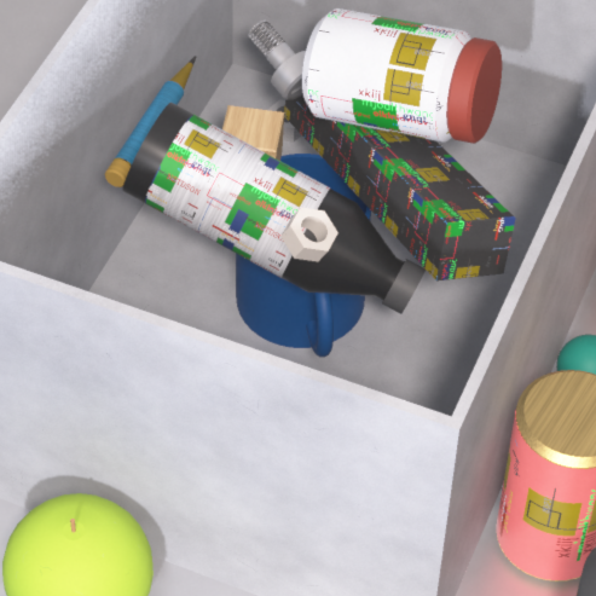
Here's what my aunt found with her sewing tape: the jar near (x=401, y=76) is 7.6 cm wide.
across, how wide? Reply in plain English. According to the information above, 7.6 cm.
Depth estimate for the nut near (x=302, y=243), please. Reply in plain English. Depth: 134.6 cm.
